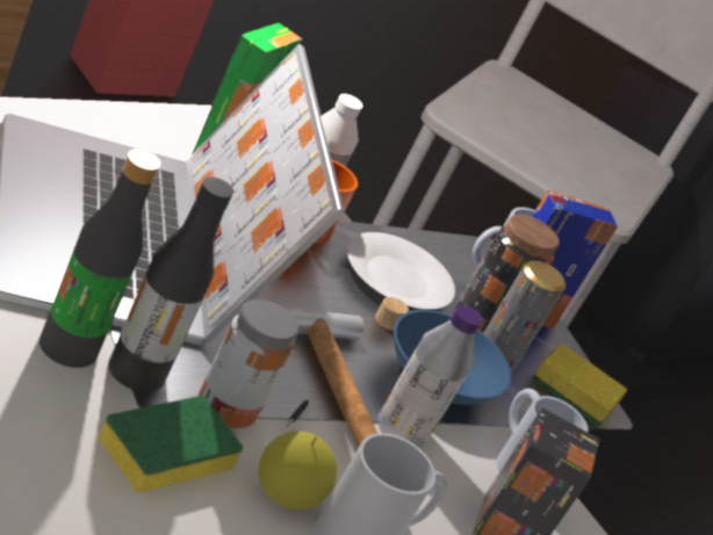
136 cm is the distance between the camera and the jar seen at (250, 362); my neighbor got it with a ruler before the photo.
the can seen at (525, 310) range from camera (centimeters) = 164
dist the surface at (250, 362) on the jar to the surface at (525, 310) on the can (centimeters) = 41
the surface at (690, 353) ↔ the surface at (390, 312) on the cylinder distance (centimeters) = 174
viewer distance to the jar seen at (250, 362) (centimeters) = 136
